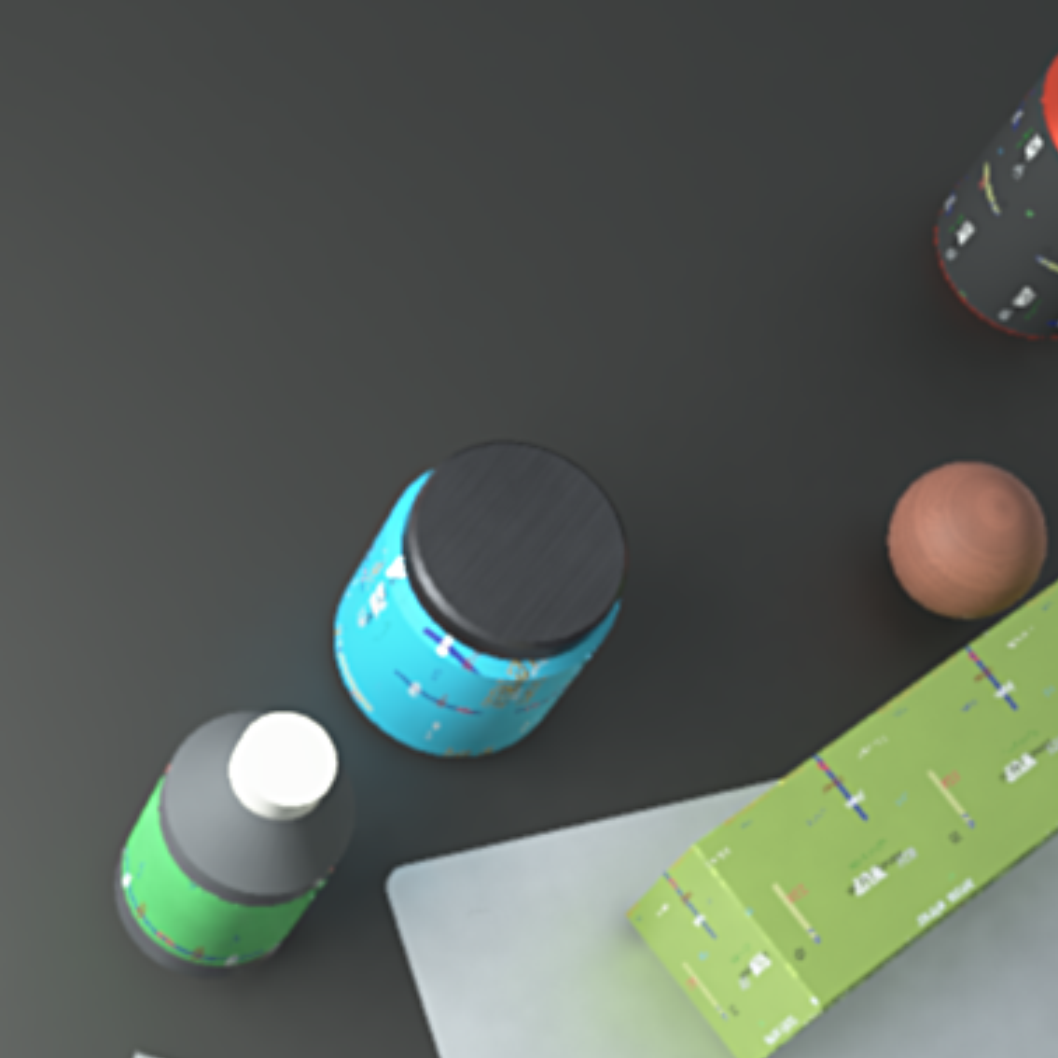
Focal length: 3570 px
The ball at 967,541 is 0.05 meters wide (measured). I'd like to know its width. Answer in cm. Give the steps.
Physical span = 5.0 cm (as stated)
There's nothing to calculate: the width is 5.0 cm.
